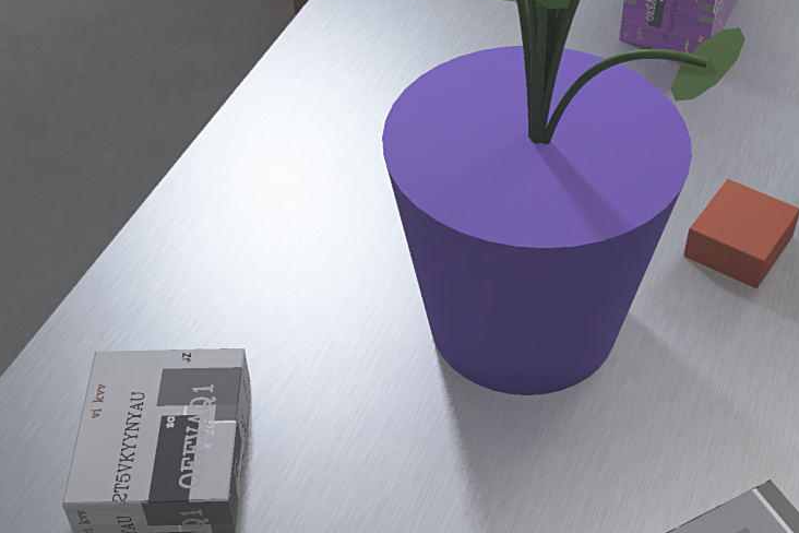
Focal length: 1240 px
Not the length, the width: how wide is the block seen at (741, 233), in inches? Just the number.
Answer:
1.9
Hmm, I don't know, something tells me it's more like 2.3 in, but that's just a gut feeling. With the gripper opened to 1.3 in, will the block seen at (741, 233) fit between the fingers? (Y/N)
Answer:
N.
